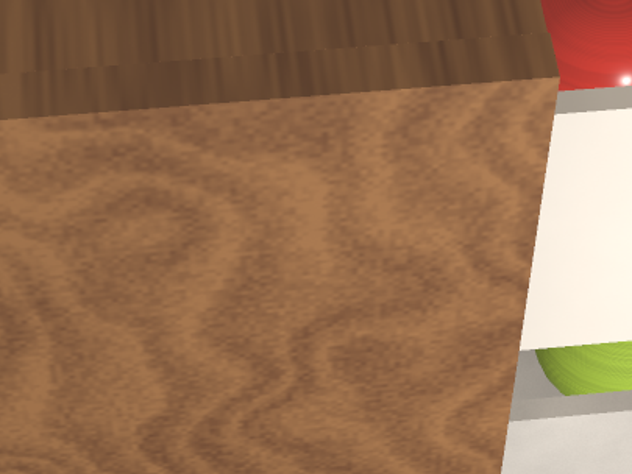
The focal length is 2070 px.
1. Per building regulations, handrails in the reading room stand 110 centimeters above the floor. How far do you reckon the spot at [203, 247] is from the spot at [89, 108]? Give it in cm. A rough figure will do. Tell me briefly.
Roughly 7 centimeters.
